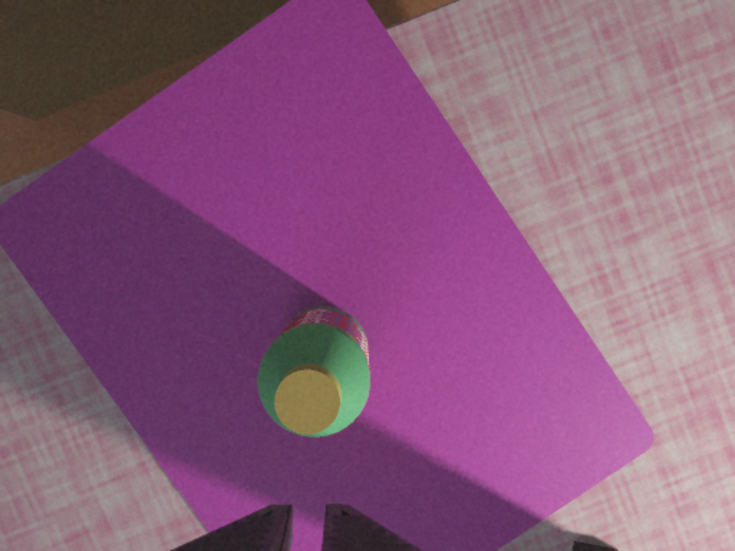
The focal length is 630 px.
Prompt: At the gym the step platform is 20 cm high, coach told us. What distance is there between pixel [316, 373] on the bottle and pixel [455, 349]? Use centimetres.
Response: 15.4 centimeters

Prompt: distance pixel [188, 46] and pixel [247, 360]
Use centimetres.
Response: 94.1 centimeters

